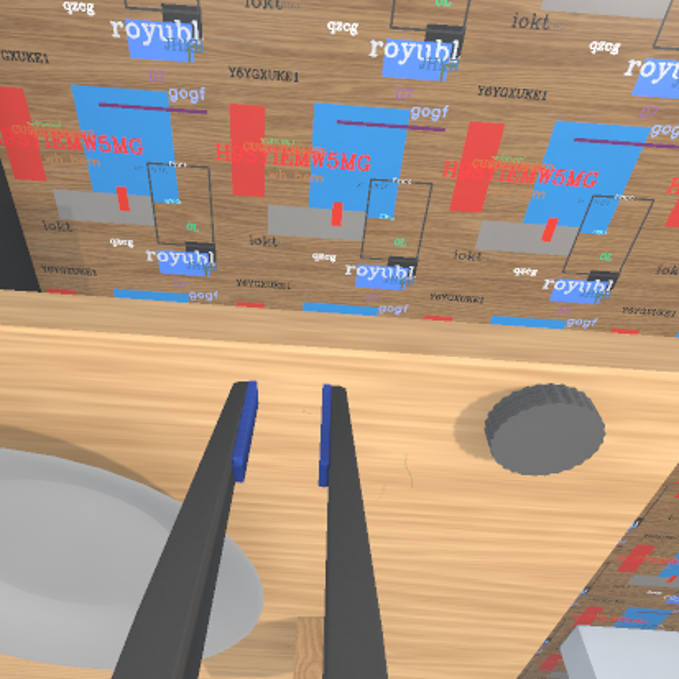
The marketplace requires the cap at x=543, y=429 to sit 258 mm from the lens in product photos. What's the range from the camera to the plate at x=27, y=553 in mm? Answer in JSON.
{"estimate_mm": 313}
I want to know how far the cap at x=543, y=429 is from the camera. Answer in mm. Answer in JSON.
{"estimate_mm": 228}
